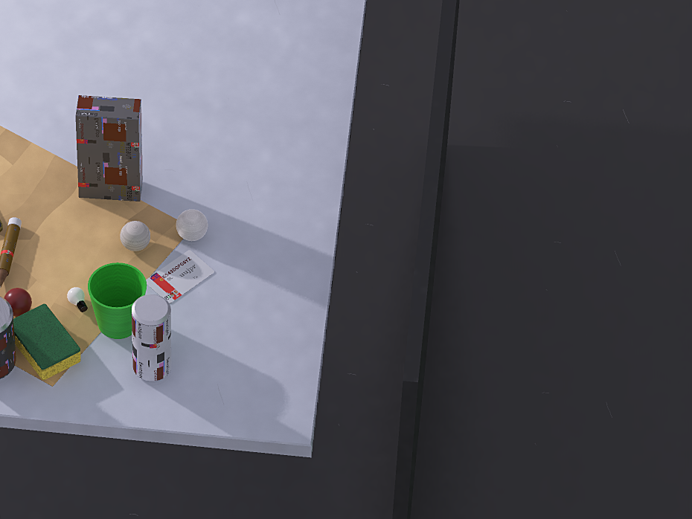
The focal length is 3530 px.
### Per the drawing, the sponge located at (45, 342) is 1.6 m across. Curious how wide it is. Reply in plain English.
I think there's been a mix-up: it looks like 0.07 m, not 1.6 m.

